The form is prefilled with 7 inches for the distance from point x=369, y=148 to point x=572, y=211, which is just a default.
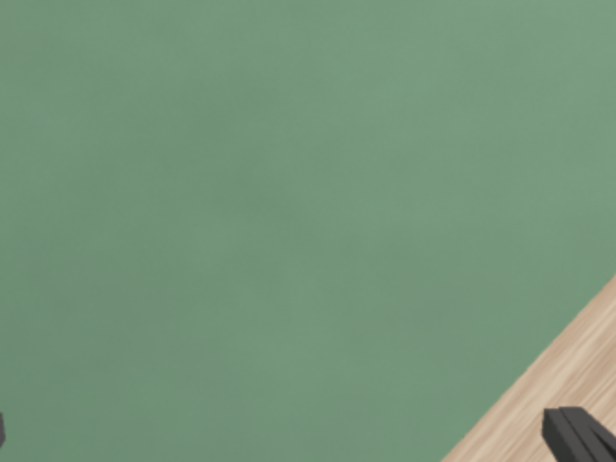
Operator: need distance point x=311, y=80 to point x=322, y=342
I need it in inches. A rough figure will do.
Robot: Approximately 3 inches
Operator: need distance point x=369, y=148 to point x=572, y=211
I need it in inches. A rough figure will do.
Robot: Approximately 2 inches
